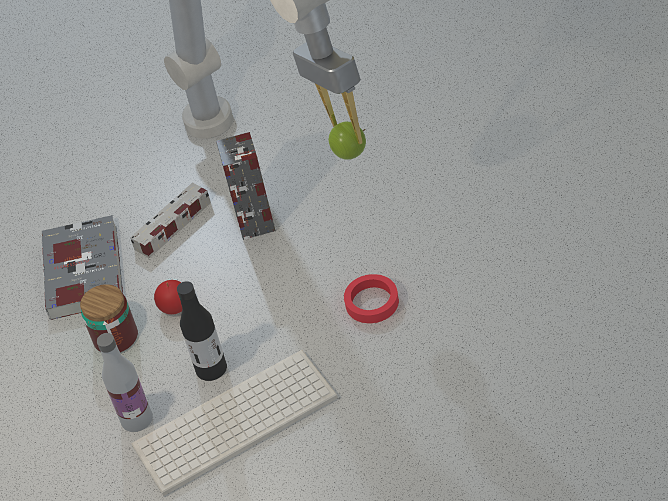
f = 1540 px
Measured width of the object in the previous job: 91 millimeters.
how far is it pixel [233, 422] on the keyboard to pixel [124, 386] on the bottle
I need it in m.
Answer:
0.21
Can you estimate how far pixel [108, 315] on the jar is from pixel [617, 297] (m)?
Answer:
0.94
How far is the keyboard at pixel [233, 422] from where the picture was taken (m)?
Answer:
2.76
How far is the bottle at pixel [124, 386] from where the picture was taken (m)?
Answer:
2.7
